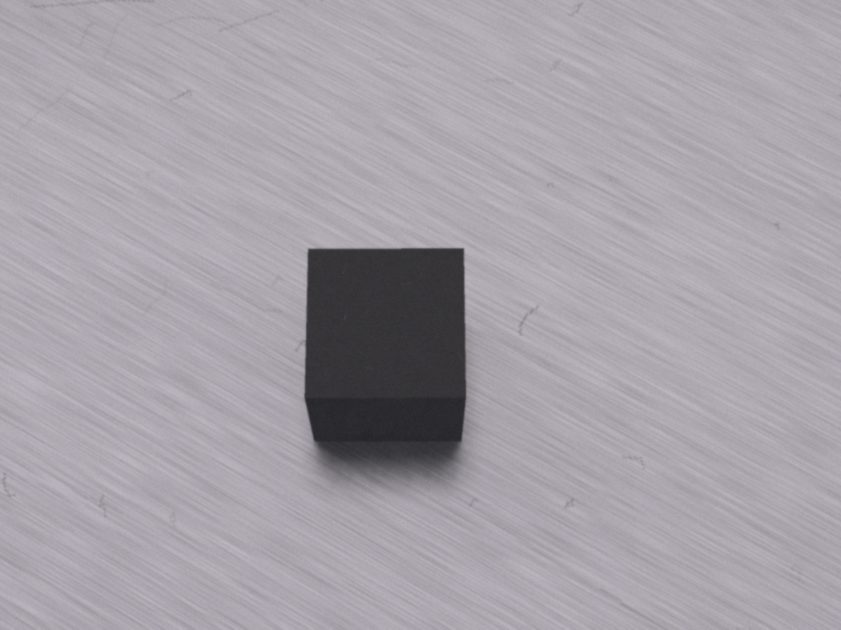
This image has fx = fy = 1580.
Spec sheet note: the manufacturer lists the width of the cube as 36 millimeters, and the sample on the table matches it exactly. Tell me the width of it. 36 millimeters
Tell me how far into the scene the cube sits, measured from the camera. 360 millimeters
